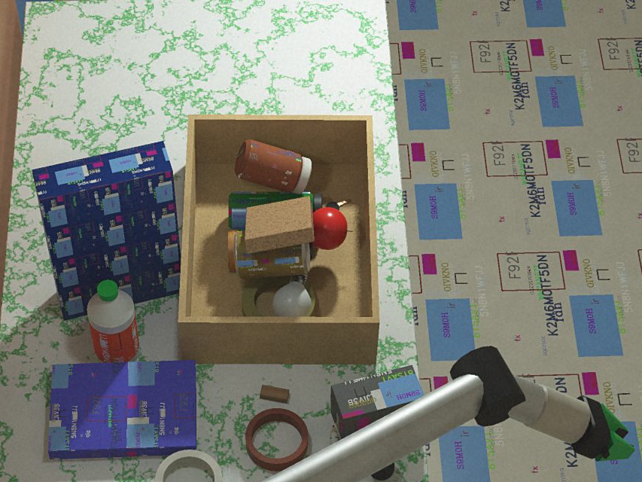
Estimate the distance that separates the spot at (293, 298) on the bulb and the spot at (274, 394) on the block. 0.15 metres
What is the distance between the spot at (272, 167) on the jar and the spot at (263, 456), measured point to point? 0.47 metres
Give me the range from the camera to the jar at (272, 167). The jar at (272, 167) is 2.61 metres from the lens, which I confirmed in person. 2.61 metres
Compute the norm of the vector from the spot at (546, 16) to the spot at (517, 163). 0.48 metres
